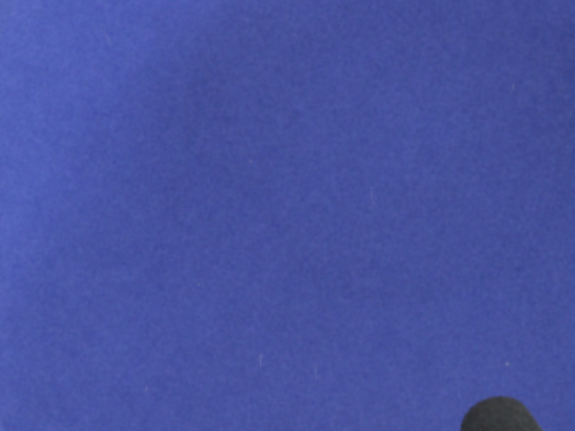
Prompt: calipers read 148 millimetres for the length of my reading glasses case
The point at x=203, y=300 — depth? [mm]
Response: 149 millimetres

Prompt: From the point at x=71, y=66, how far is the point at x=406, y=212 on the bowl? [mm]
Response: 65 millimetres

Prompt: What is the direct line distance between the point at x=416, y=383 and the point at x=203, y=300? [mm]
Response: 43 millimetres

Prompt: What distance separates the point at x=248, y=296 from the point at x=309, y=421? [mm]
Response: 25 millimetres

